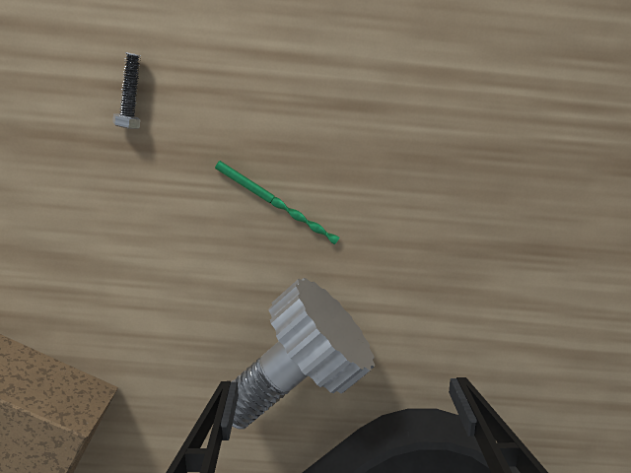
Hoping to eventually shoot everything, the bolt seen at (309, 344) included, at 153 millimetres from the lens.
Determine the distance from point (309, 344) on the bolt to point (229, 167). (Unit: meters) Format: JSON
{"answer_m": 0.08}
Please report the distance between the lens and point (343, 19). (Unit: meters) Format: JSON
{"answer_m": 0.183}
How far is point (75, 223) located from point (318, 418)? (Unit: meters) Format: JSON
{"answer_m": 0.15}
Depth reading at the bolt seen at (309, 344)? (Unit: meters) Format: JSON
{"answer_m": 0.176}
